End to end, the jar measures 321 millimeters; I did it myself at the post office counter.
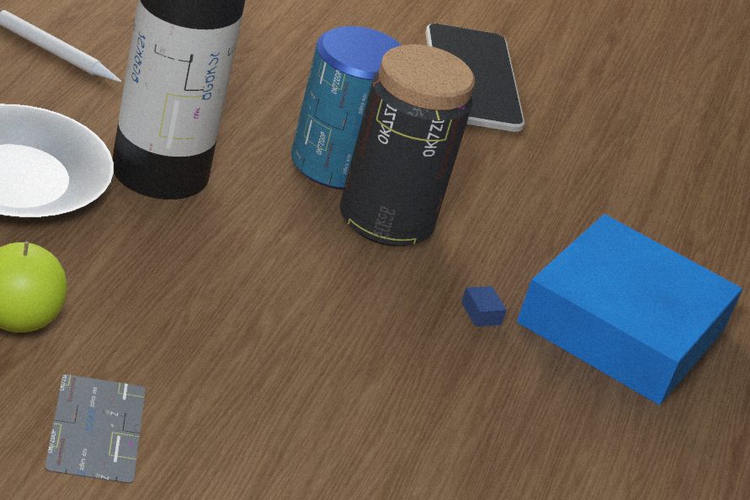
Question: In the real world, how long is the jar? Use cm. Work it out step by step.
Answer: Physical size ≈ 32.1 cm (from the question)
Answer: 32.1 cm
